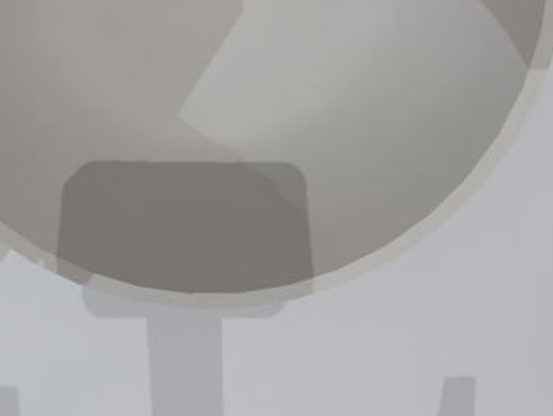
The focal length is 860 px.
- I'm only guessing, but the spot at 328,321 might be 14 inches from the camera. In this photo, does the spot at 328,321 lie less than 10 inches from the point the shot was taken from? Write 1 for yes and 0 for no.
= 1
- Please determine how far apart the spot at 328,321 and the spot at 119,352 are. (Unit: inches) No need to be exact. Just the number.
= 2
